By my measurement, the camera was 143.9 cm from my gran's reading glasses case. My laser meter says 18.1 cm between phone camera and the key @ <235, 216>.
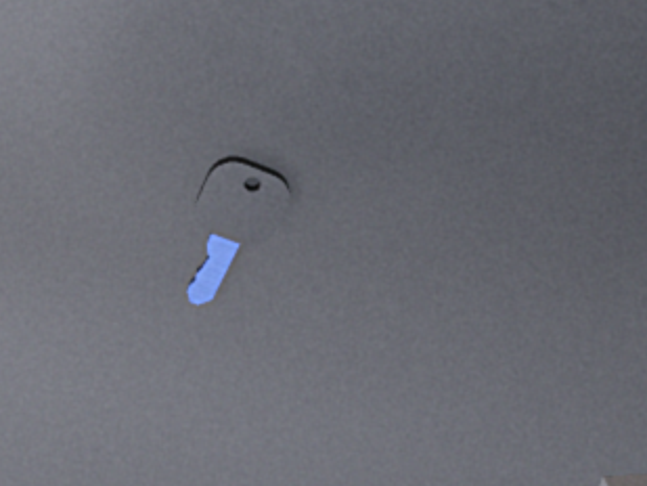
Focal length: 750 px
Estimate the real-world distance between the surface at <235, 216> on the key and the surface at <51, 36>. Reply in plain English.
5.8 cm
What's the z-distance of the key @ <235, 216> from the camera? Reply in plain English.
It's 18.1 cm away.
